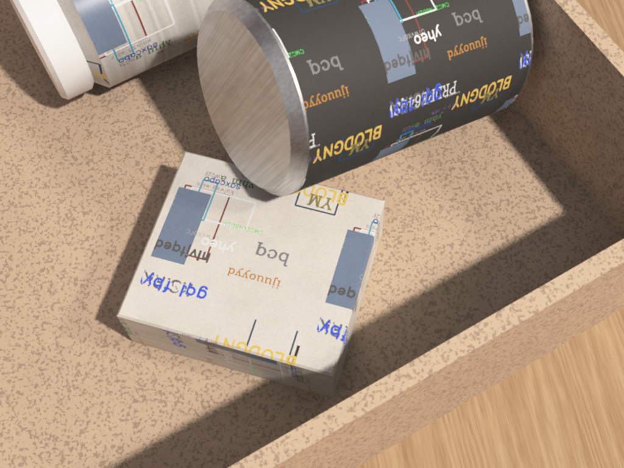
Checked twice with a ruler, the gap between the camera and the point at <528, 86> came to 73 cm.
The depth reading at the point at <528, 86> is 73 cm.
